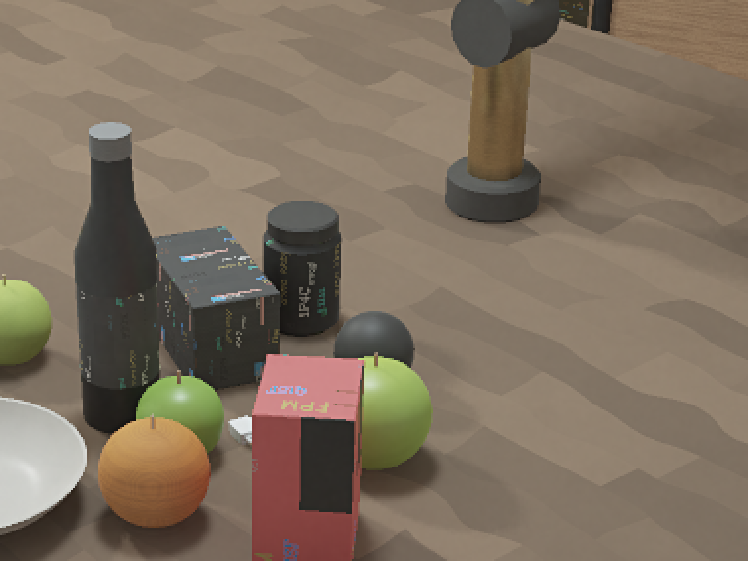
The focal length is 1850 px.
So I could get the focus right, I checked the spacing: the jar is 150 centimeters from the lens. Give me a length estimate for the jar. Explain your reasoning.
Distance from the camera = 150.0 cm (your figure)
Edges: (302, 201), (302, 335)
Size in the image = 335 - 201 = 134 px
Physical size = distance from the camera · size in the image / focal length = 150.0 · 134 / 1850 = 10.9 cm
